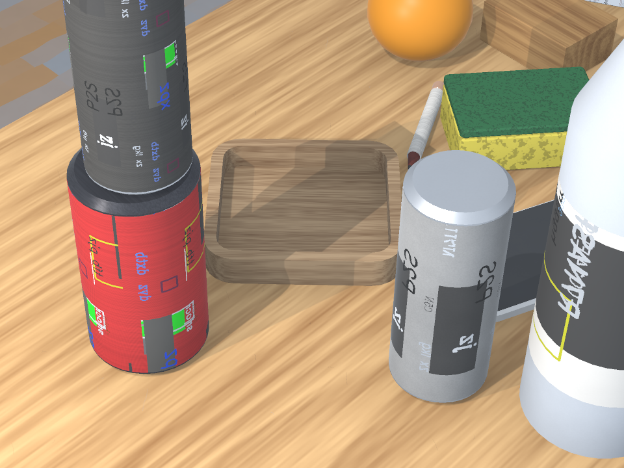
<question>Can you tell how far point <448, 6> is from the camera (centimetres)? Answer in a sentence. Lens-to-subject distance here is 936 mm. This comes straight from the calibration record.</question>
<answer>It's 93.6 centimetres away.</answer>
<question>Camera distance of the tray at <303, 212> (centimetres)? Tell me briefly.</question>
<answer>85.5 centimetres from the camera.</answer>
